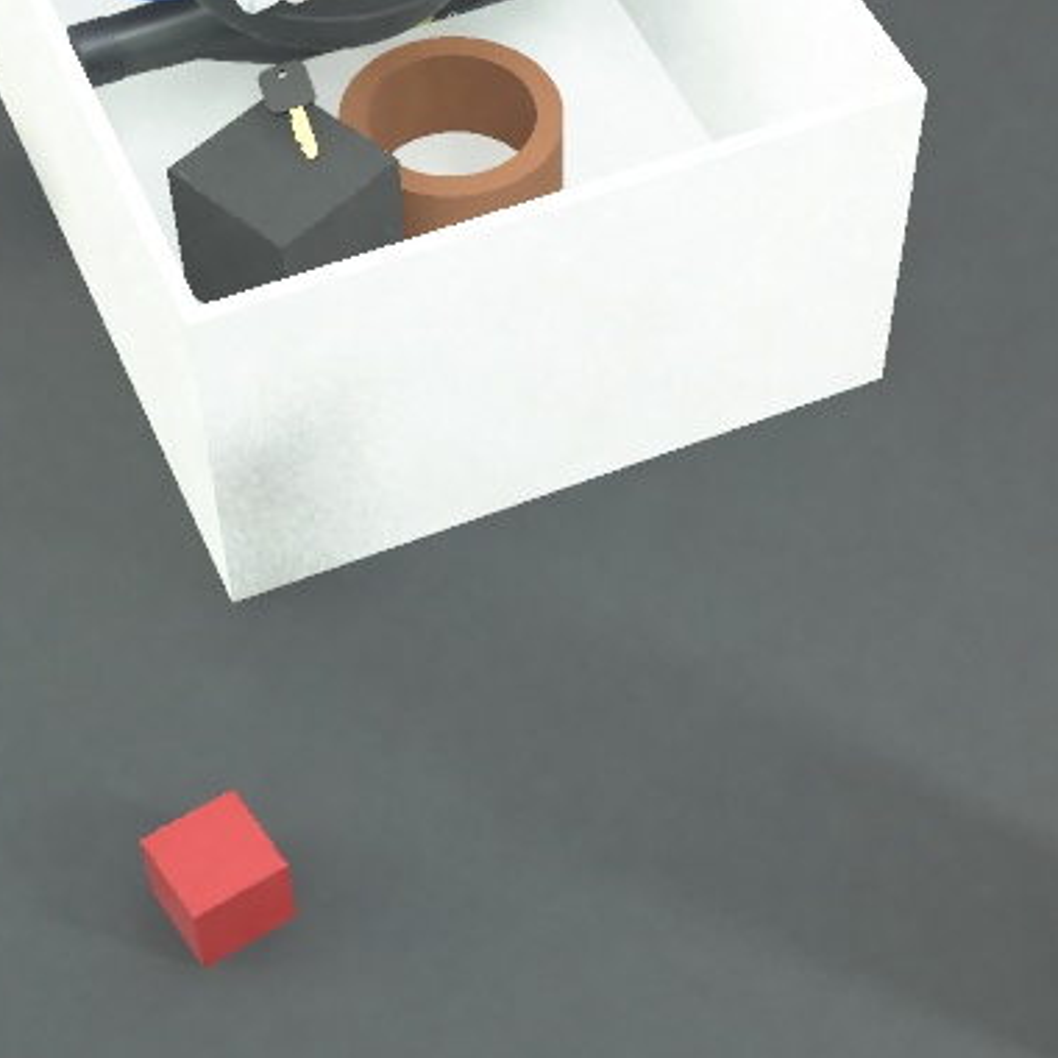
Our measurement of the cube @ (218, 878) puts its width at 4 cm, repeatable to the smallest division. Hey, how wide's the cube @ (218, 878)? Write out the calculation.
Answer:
True size: about 4.0 cm (from the question)
So the width is 4.0 cm.
